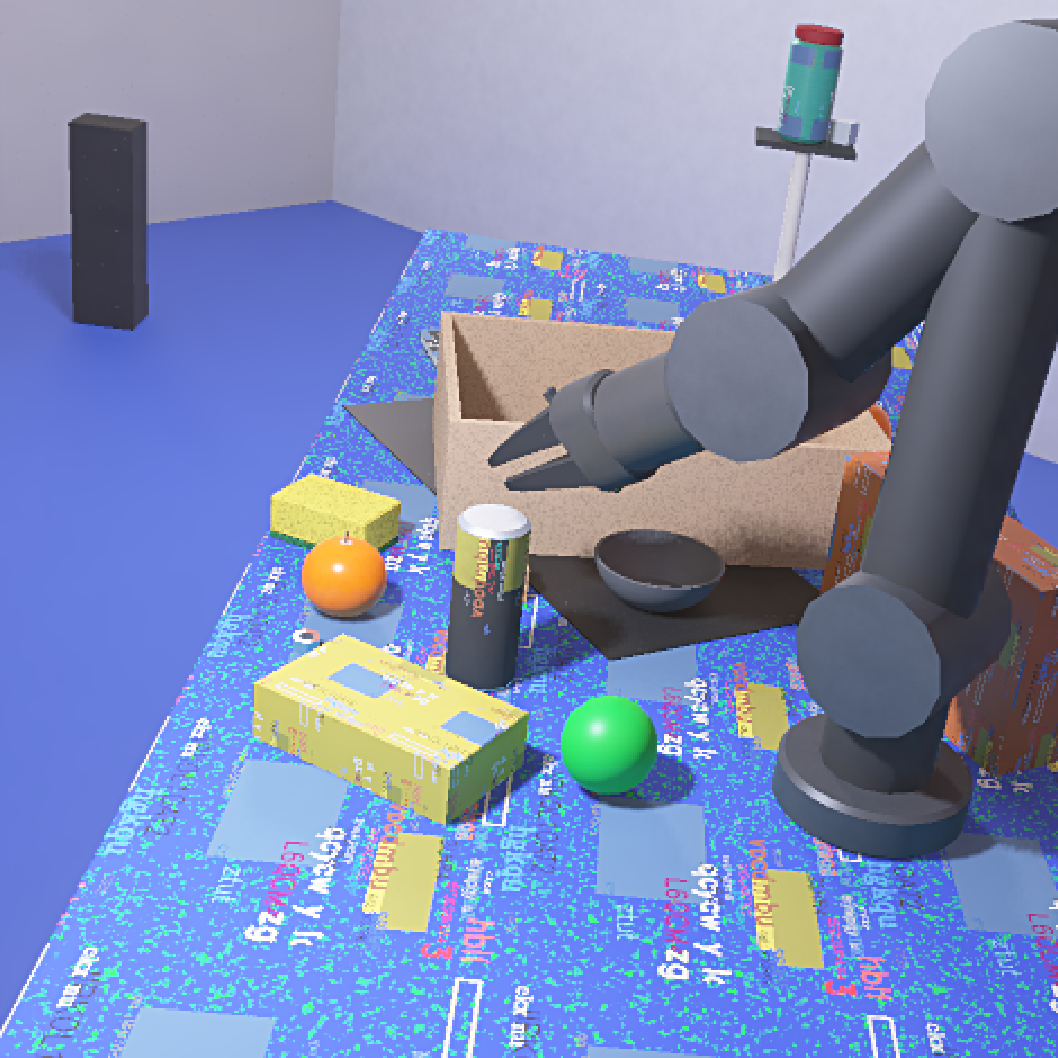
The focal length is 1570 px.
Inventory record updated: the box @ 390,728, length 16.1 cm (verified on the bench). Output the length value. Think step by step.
True size = 16.1 cm (from the question)
Answer: 16.1 cm
